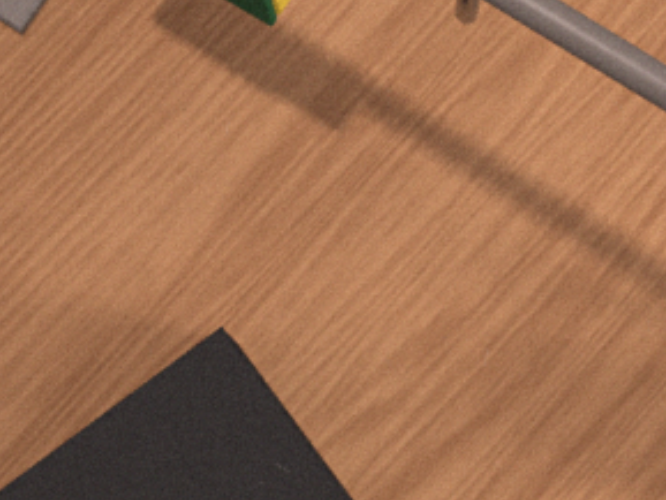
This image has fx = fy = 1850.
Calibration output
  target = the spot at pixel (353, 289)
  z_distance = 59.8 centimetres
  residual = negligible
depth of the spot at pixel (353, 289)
59.8 centimetres.

